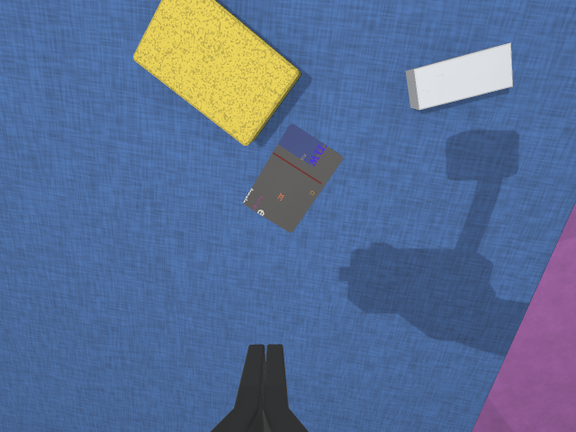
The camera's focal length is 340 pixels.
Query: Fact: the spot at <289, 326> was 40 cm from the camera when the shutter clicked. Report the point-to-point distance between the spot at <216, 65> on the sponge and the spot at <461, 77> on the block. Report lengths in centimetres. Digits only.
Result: 19
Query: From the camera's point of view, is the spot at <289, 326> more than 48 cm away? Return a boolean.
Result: False
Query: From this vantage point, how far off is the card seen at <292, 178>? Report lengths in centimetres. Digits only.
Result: 33.6
